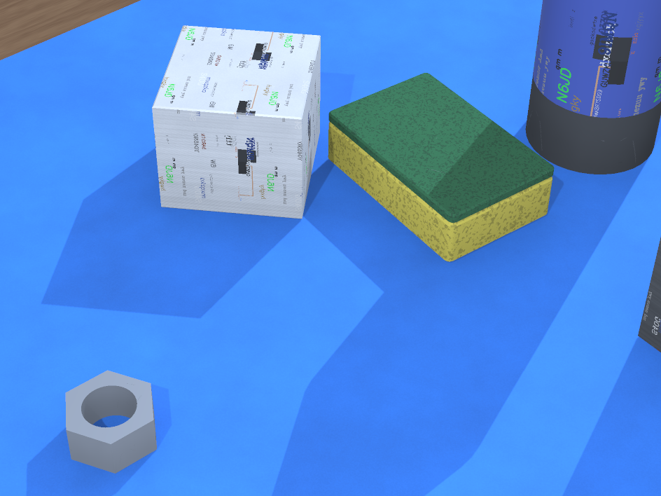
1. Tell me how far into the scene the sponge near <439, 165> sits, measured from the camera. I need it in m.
Looks like 0.705 metres.
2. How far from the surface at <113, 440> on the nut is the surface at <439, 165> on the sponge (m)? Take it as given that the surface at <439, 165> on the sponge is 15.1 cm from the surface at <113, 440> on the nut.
Using the given value, 0.151 metres.
